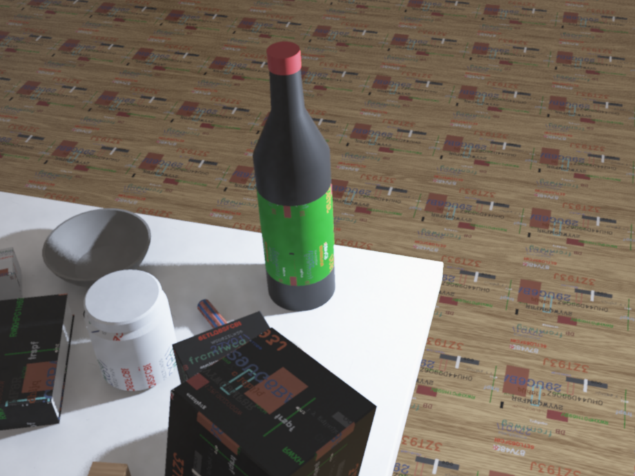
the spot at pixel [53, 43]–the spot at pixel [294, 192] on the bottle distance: 218 cm
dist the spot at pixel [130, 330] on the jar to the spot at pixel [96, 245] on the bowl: 24 cm
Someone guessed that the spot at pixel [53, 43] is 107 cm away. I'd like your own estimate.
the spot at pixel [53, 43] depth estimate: 280 cm
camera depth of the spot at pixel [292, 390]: 40 cm
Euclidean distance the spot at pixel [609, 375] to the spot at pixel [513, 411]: 22 cm
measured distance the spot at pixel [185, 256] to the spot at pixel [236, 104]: 151 cm
